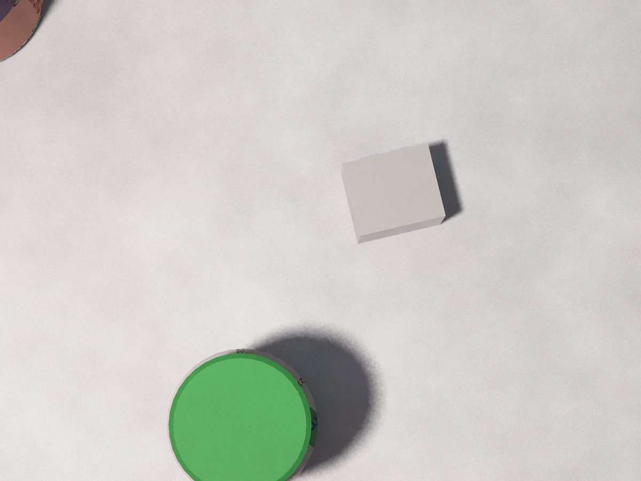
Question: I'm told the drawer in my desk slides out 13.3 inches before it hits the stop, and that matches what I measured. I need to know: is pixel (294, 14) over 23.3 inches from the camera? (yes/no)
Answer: yes

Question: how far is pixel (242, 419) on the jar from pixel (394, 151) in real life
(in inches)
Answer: 6 inches

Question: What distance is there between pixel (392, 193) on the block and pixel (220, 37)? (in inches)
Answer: 4.6 inches

